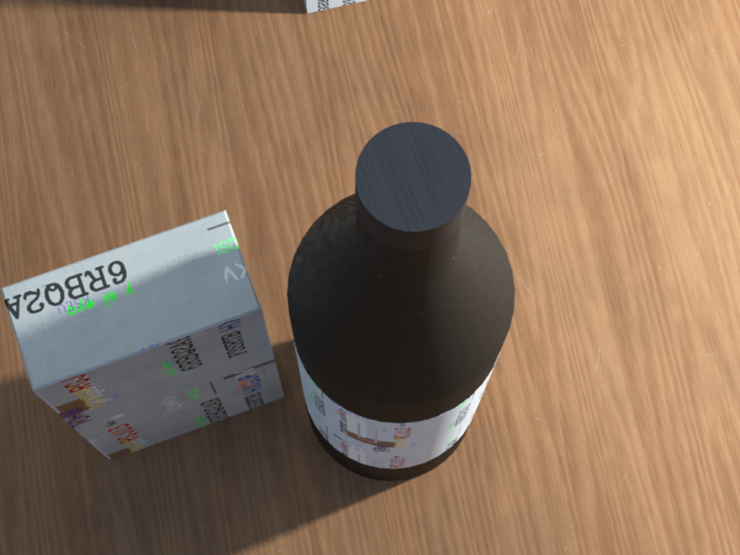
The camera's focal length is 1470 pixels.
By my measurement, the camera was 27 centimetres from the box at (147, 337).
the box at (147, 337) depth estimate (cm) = 27
